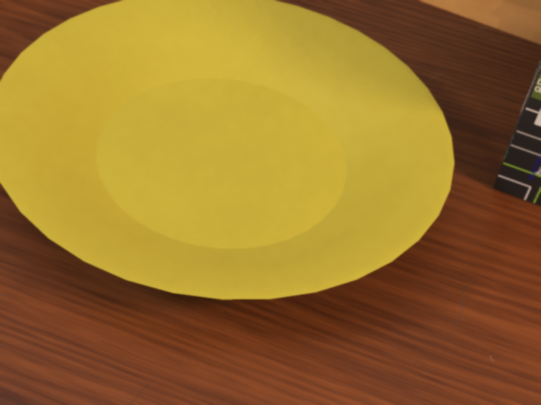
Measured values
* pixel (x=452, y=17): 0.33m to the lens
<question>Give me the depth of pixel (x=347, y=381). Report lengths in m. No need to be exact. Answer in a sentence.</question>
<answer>The camera is 0.21m from pixel (x=347, y=381).</answer>
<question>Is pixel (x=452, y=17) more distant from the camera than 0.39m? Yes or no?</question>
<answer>no</answer>
